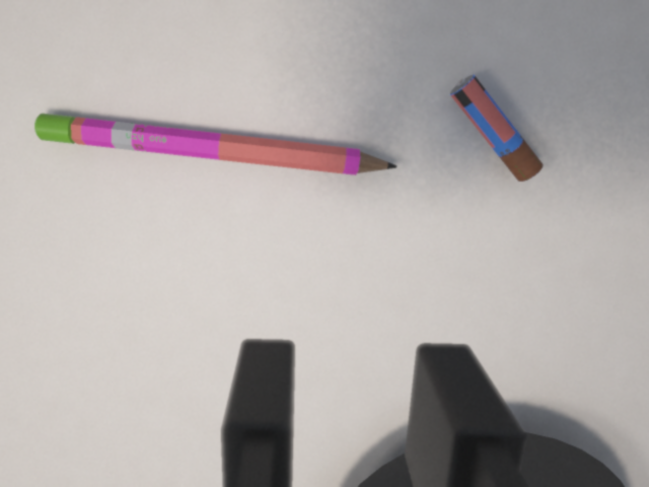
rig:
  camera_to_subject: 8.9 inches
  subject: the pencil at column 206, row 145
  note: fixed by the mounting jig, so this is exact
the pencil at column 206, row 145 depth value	8.9 inches
